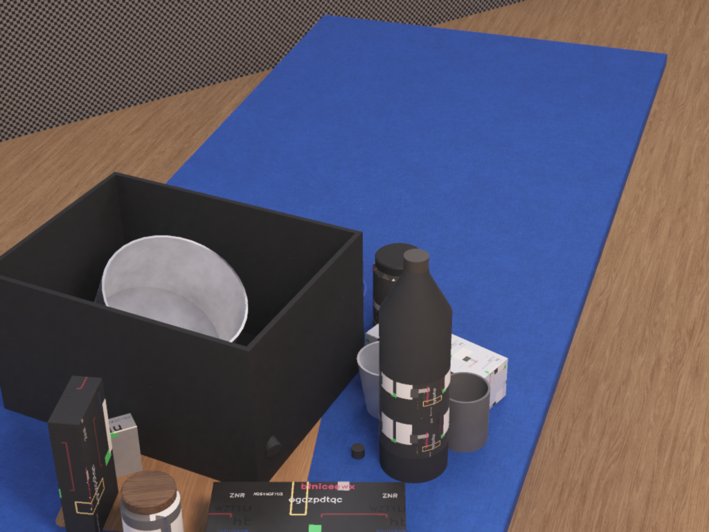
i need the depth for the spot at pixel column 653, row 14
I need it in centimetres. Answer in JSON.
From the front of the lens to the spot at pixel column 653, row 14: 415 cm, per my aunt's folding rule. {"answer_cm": 415}
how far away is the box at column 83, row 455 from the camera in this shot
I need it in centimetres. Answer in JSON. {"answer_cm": 115}
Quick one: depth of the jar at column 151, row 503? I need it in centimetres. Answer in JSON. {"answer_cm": 113}
